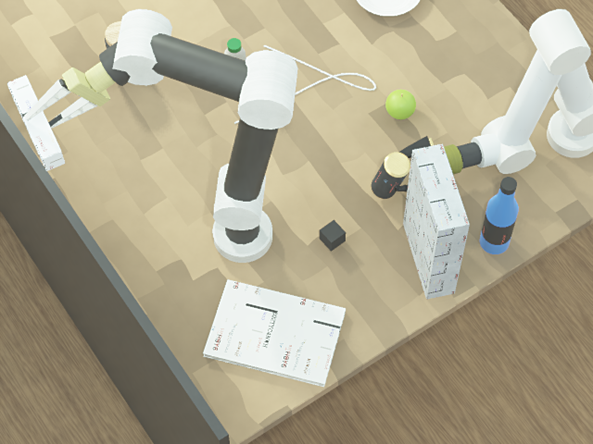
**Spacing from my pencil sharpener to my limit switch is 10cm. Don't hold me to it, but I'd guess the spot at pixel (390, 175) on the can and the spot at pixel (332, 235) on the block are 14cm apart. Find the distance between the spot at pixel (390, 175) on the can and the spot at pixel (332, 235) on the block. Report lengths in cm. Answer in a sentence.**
Measured in 3D, the distance from the spot at pixel (390, 175) on the can to the spot at pixel (332, 235) on the block is 17cm.

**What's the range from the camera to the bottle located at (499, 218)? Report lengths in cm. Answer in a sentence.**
Along the camera's viewing axis, the bottle located at (499, 218) is 267cm out.

